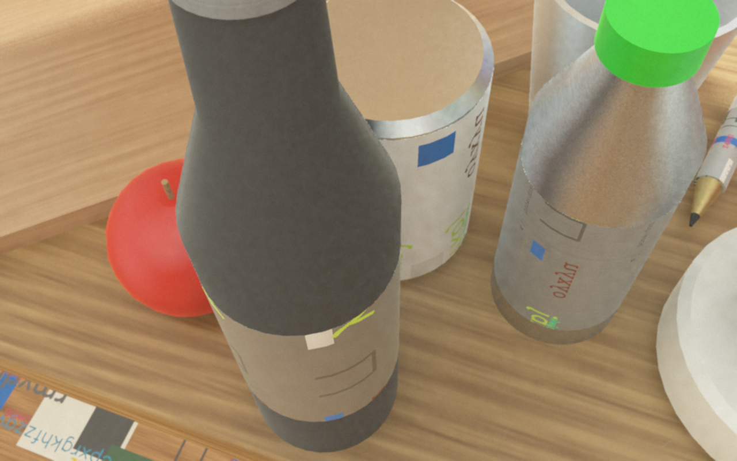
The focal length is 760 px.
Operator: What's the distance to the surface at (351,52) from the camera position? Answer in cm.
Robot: about 26.8 cm
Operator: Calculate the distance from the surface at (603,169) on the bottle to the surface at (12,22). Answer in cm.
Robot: about 34.2 cm
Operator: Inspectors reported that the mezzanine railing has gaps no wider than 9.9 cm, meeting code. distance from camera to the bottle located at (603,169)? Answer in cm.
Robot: about 22.8 cm
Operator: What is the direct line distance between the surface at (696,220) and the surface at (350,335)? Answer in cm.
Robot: about 20.5 cm
